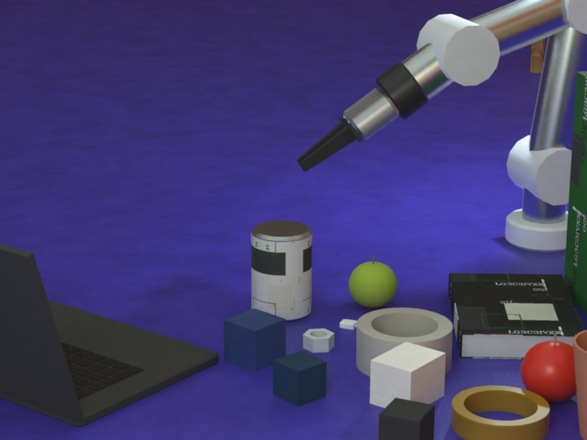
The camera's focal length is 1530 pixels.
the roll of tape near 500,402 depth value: 5.3 ft
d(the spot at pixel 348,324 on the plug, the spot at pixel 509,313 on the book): 0.6 ft
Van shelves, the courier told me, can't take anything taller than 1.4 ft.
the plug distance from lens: 6 ft
